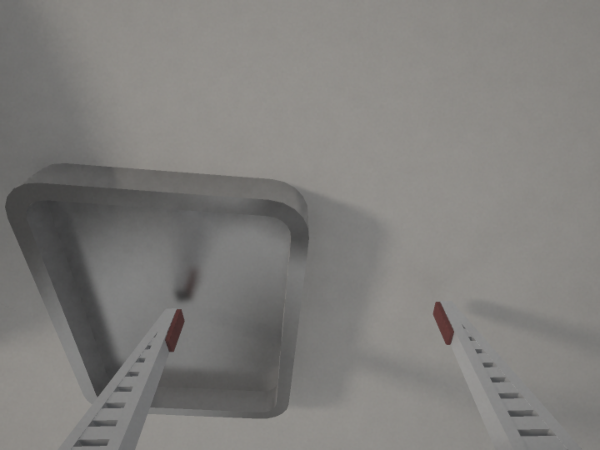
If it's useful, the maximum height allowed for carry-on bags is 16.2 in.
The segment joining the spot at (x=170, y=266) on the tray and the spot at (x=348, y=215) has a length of 2.6 in.
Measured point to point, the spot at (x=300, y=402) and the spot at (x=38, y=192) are 5.7 in apart.
